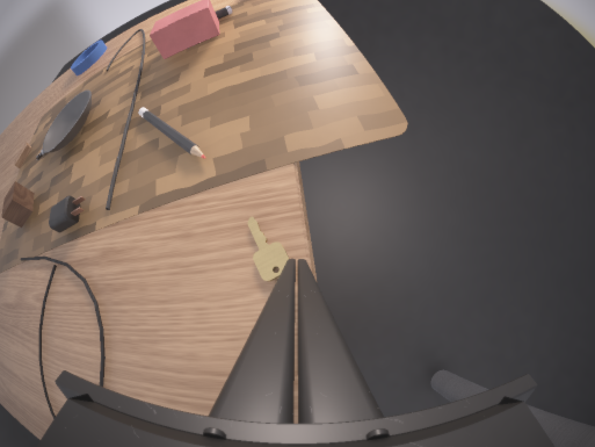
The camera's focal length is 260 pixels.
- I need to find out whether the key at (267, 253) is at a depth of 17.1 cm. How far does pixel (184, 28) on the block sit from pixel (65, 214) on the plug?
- Approximately 26.3 cm
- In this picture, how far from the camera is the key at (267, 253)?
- Approximately 15.7 cm
